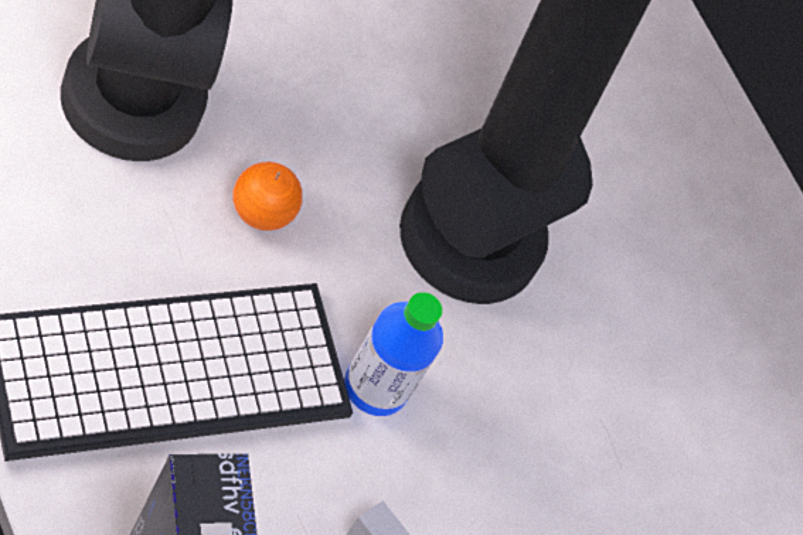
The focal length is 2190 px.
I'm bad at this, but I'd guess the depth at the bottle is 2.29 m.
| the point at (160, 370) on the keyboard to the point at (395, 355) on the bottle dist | 0.2 m |
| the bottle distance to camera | 1.84 m |
